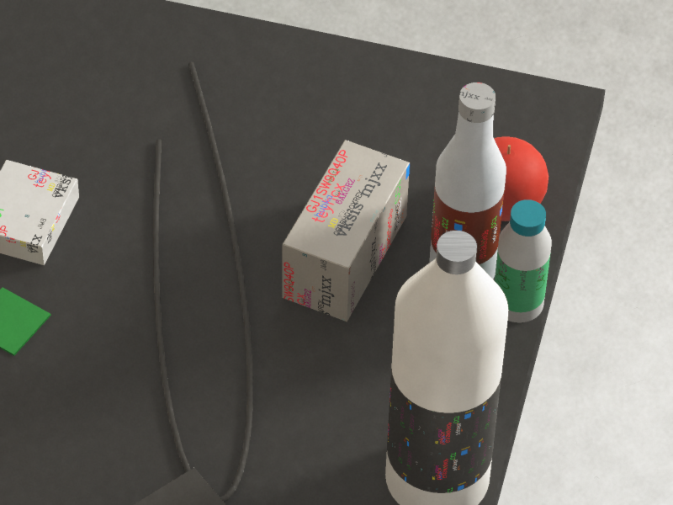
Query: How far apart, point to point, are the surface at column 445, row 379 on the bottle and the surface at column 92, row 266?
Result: 0.45 meters
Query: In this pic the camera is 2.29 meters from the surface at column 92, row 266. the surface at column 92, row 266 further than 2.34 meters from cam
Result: No
